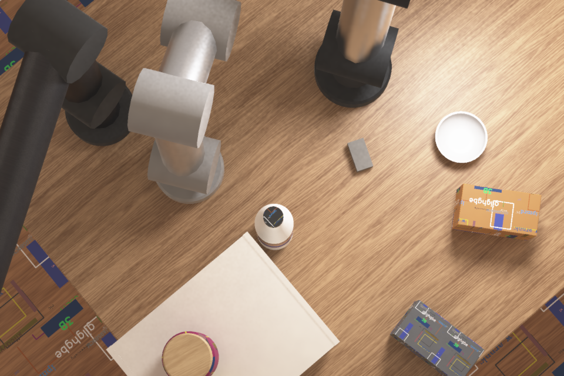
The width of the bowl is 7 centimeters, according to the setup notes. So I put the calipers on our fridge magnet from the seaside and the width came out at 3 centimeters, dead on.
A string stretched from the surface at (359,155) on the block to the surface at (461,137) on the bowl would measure 14 centimeters.
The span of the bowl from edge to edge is 7 centimeters.
